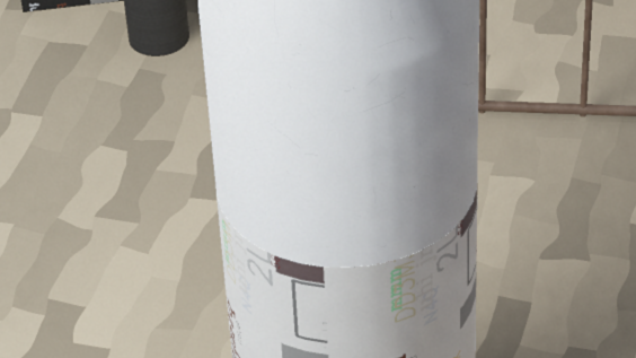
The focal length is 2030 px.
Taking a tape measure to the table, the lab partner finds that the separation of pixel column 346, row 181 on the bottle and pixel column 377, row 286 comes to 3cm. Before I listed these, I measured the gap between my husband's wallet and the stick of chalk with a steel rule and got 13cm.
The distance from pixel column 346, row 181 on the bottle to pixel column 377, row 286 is 3cm.
